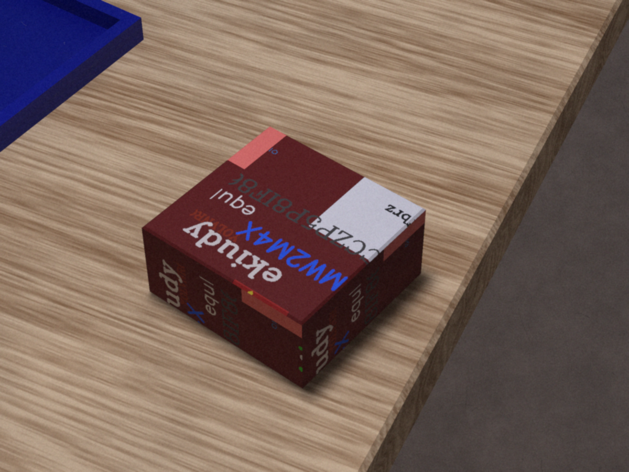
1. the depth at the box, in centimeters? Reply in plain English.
It's 44.5 centimeters away.
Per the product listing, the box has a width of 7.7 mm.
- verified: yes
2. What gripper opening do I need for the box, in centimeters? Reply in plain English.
Roughly 7.7 centimeters. The 7.7 mm figure must have the wrong number or unit.
